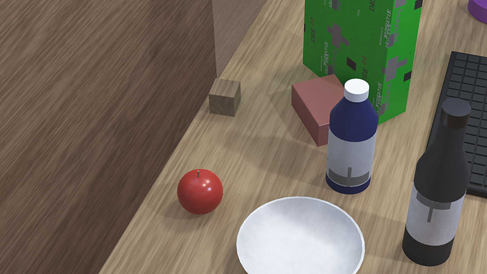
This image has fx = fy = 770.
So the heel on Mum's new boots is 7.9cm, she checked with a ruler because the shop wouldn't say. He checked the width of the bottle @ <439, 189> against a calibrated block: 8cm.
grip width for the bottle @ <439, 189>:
8cm
